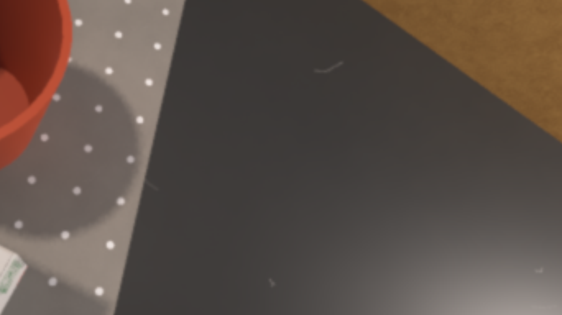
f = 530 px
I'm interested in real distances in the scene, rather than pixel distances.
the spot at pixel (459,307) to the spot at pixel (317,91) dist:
0.138 metres
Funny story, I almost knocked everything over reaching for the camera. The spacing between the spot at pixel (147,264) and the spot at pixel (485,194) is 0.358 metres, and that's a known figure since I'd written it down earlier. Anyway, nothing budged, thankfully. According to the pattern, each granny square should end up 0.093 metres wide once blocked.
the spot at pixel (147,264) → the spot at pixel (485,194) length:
0.358 metres
